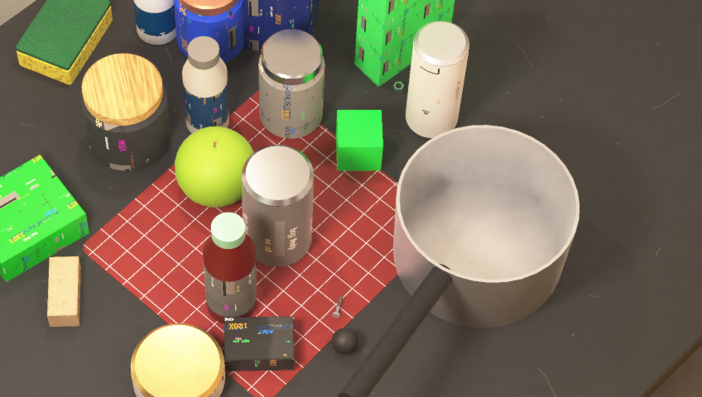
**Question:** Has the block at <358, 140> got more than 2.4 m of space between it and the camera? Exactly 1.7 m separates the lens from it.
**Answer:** No.

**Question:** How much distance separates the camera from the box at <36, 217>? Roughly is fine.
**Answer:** Approx. 1.6 m.

